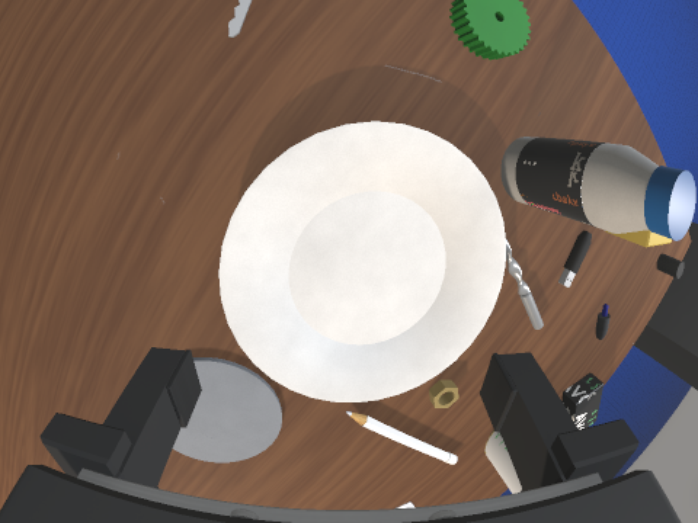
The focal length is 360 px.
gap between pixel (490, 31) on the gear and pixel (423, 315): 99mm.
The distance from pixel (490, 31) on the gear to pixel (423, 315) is 99mm.
